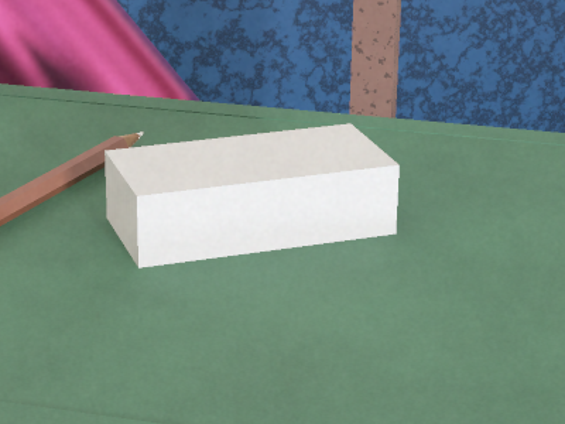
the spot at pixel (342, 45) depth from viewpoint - 3960 mm
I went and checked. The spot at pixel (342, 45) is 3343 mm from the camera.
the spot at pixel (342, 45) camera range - 3343 mm
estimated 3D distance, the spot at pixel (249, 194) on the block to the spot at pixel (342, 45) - 3001 mm
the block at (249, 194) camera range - 366 mm
